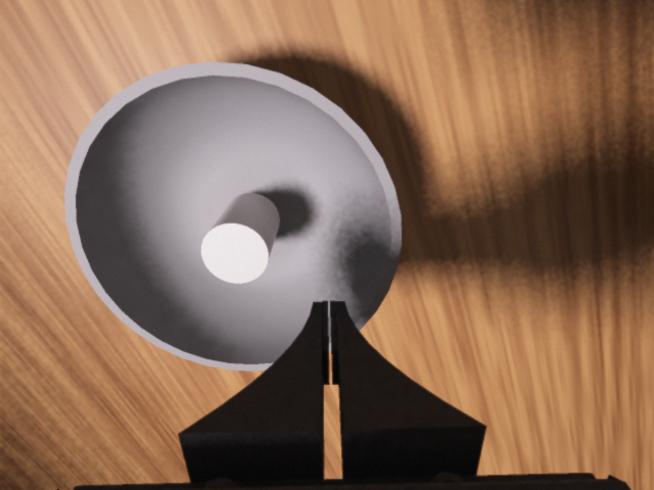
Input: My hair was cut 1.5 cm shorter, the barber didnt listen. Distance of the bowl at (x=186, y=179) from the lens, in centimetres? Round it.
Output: 14
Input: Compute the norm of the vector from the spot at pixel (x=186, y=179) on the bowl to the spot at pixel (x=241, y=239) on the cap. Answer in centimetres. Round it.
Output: 4
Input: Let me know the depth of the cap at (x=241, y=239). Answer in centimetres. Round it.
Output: 11
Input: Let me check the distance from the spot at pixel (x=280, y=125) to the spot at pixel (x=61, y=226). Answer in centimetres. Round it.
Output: 10
